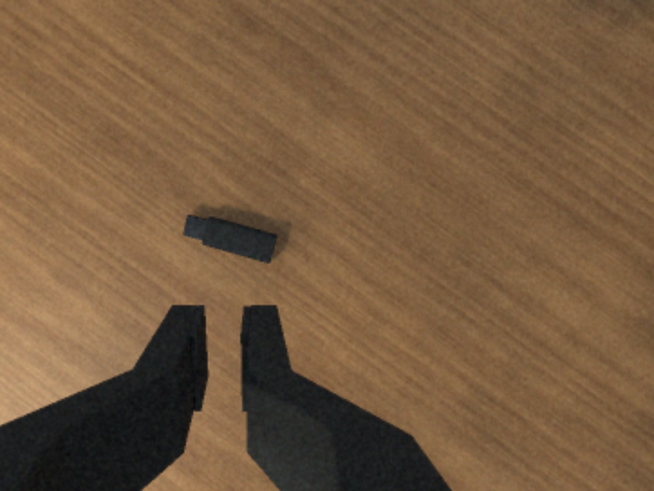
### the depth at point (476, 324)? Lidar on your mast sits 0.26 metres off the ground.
0.23 metres

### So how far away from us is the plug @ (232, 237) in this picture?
0.22 metres

